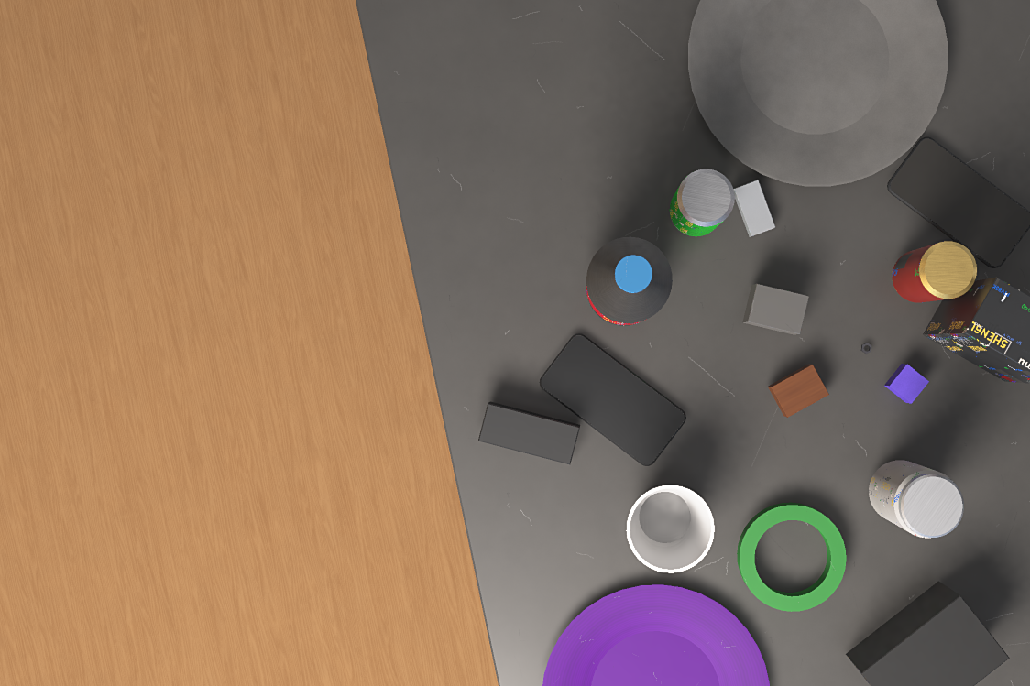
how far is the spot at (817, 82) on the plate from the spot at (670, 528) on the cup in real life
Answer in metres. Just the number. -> 0.47
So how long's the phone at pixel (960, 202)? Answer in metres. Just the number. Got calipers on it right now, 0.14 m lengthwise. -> 0.14
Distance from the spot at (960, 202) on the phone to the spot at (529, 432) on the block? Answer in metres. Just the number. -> 0.48
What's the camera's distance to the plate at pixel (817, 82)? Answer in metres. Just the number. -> 1.53
